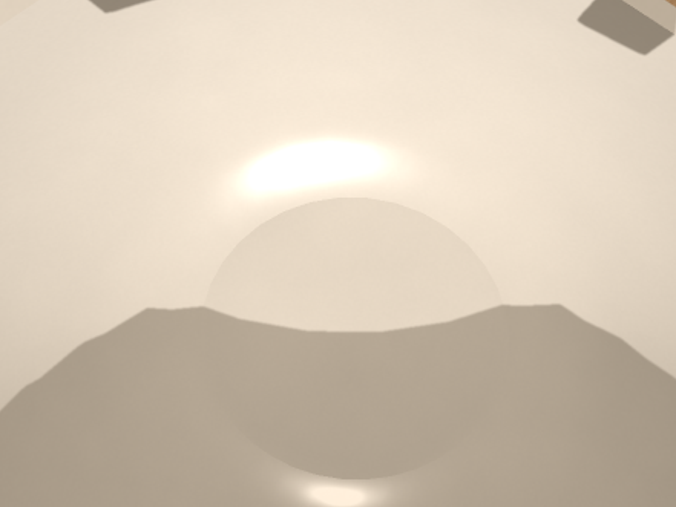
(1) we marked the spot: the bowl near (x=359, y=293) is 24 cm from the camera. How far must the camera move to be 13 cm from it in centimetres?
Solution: 11
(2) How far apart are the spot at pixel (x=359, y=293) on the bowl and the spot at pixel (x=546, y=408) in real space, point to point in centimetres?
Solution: 7.2
